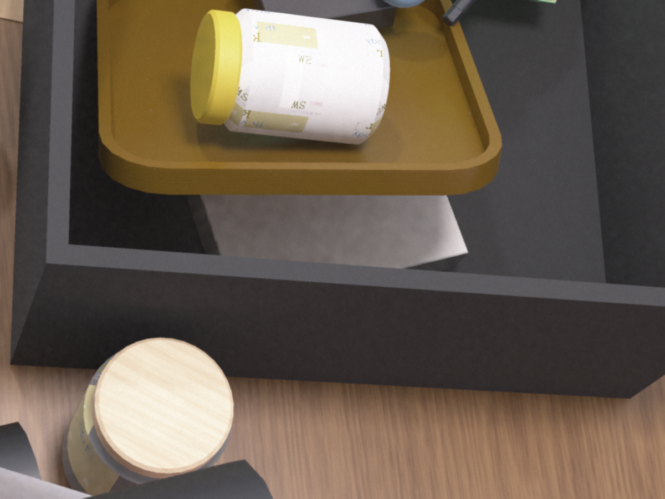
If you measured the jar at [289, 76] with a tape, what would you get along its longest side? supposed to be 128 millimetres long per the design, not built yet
Maybe 113 millimetres.
